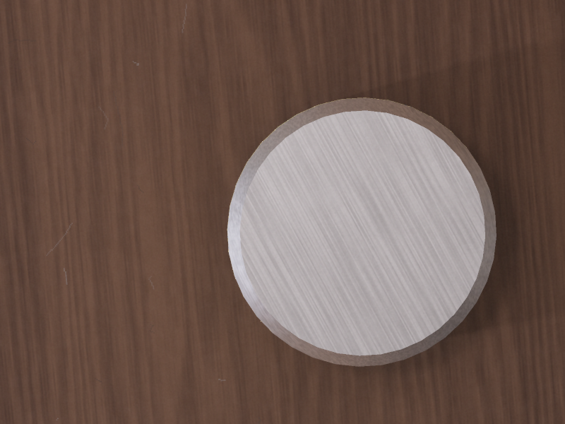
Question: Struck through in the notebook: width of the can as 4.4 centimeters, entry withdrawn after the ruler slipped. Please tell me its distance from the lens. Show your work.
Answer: Physical size ~ 8.4 cm
Edges: (242, 172), (481, 291)
Apparent size = sqrt((481 - 242)**2 + (291 - 172)**2) = 267 px
Focal length ~ 1740 px
Distance = focal length * physical size / apparent size = 1740 * 8.4 / 267 = 54.7 cm
